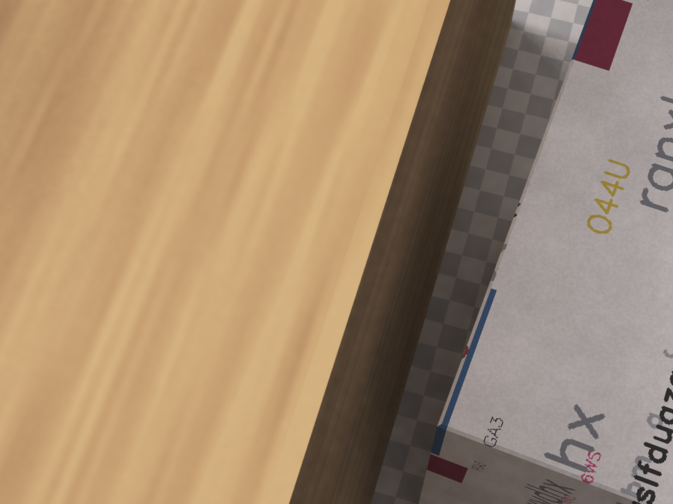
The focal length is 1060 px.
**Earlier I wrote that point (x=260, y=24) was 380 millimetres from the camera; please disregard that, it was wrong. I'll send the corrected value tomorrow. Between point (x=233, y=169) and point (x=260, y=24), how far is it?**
About 33 millimetres.

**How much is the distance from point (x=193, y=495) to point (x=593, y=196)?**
About 135 millimetres.

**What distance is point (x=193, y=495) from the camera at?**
About 180 millimetres.

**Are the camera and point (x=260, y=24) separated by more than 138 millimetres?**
Yep.

